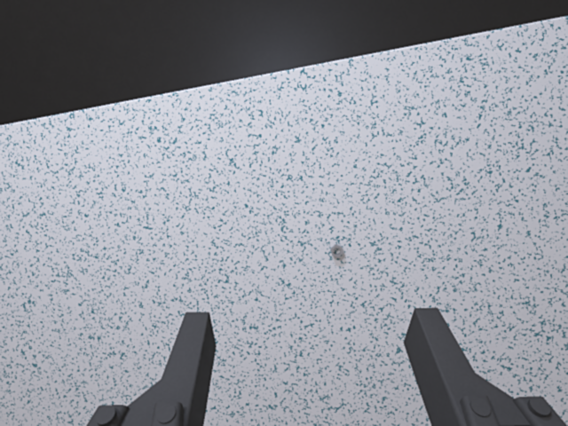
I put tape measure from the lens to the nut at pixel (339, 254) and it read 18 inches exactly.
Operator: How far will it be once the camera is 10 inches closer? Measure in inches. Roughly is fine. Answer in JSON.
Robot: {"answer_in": 8}
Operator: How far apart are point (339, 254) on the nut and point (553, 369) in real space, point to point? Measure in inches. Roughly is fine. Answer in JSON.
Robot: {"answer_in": 12}
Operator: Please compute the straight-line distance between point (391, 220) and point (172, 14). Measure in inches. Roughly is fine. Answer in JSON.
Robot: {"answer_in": 61}
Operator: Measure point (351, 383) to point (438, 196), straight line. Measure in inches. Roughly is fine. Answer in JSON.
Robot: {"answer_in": 11}
